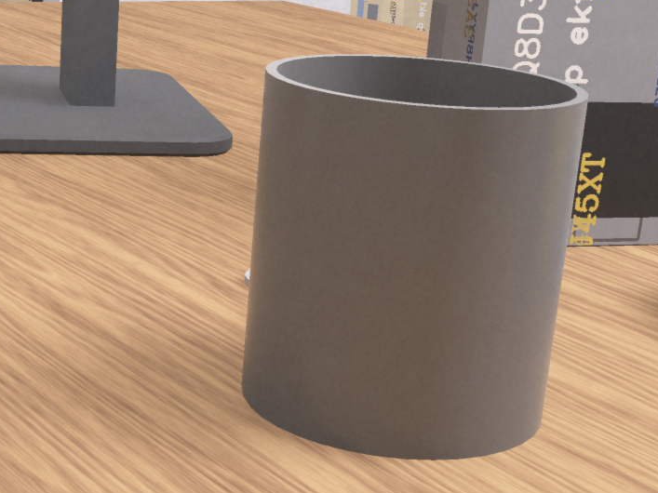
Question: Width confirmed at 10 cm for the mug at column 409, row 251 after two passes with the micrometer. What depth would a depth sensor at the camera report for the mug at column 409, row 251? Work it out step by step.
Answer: Real size ≈ 10.0 cm (as stated)
Opposite edges: (253, 242), (562, 273)
Apparent size = √((562 − 253)² + (273 − 242)²) = 311 px
Focal length ≈ 1420 px
Distance from the camera = focal length × real size / apparent size = 1420 × 10.0 / 311 = 45.7 cm
